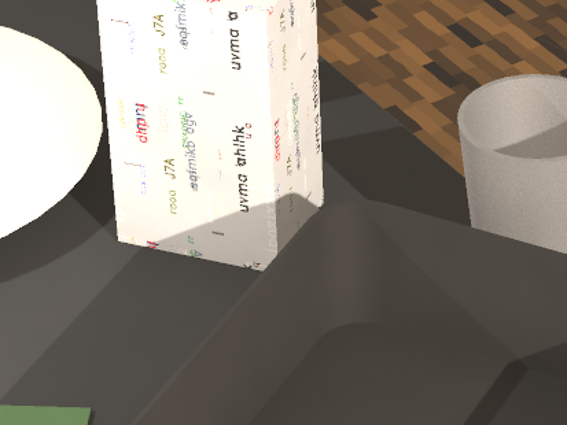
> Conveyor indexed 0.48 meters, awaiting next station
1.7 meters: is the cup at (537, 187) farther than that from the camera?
No.
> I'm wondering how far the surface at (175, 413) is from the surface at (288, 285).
0.1 meters.
